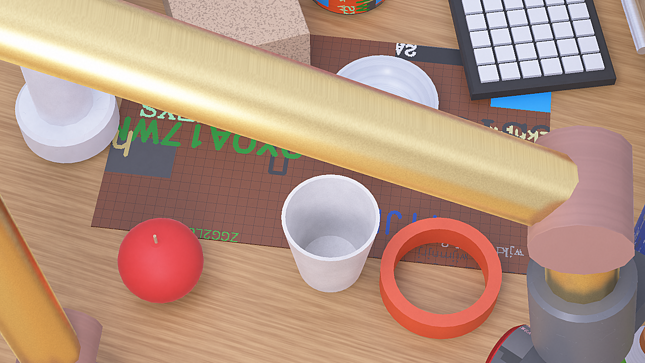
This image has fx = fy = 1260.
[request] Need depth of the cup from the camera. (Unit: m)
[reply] around 1.041 m
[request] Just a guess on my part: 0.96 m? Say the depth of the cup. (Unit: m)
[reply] around 1.041 m
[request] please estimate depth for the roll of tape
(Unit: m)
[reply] around 1.035 m
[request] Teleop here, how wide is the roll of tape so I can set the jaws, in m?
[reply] around 0.096 m
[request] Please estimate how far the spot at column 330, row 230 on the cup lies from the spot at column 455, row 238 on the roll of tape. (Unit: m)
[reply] around 0.103 m
